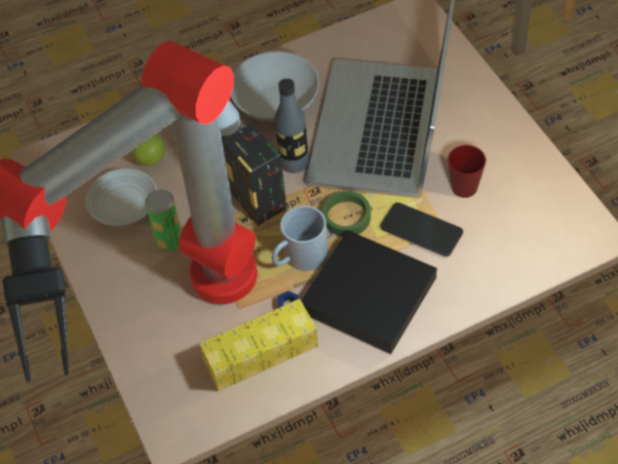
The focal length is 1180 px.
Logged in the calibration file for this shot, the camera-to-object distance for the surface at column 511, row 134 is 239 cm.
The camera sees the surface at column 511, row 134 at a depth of 239 cm.
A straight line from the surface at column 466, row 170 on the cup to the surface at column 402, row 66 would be 31 cm long.
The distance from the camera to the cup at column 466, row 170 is 231 cm.
